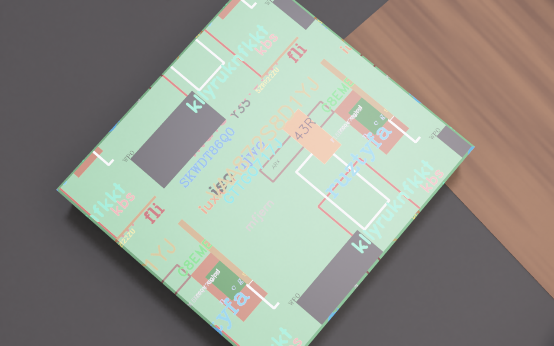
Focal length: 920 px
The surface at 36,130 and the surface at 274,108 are 8.2 centimetres apart.
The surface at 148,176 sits 27.5 centimetres from the camera.
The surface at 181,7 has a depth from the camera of 31.1 centimetres.
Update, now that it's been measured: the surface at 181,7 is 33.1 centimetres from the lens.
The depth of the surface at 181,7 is 33.1 centimetres.
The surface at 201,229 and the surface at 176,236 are 0.8 centimetres apart.
